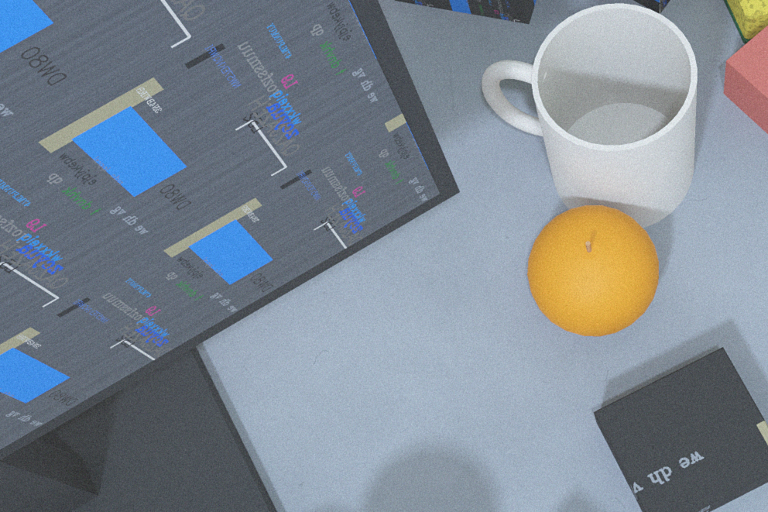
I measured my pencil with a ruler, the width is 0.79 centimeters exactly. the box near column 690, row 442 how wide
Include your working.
Depth ≈ 62.8 cm
Edge pixels: (624, 476), (757, 407)
Span in the image = sqrt((757 - 624)^2 + (476 - 407)^2) = 150 px
Focal length ≈ 1210 px
Physical span = depth * span in the image / focal length = 62.8 * 150 / 1210 = 7.8 cm
